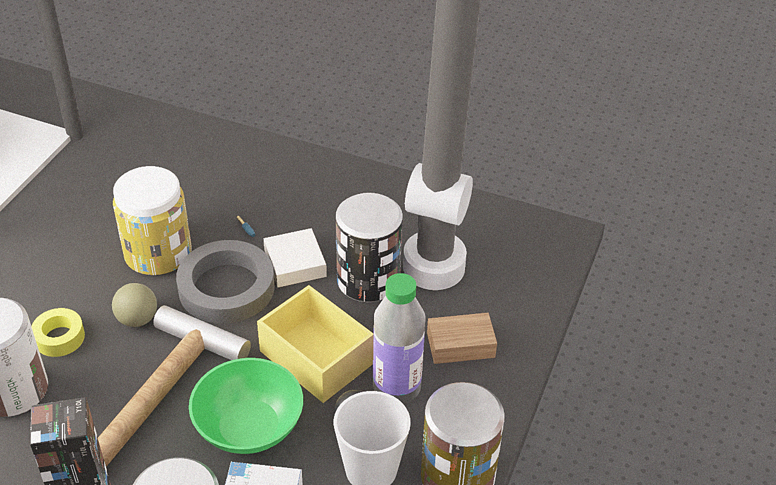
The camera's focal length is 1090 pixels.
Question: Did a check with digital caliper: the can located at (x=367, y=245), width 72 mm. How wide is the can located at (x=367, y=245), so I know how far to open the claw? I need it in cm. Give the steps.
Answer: Real span ≈ 7.2 cm (given)
Answer: 7.2 cm
